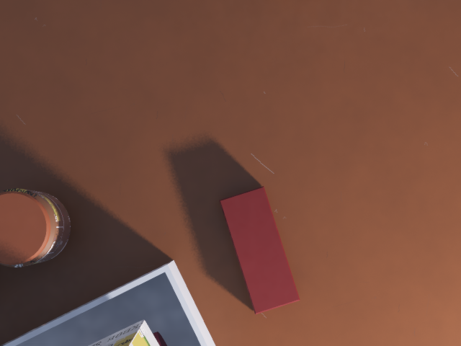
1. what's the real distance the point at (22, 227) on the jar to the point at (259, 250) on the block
Roughly 10 inches.
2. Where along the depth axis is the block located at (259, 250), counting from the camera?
Roughly 47.3 inches.
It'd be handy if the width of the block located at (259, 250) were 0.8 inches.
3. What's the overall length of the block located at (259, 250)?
Roughly 4.9 inches.
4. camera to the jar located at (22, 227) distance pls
Roughly 43.2 inches.
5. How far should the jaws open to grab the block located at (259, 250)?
Roughly 2 inches.
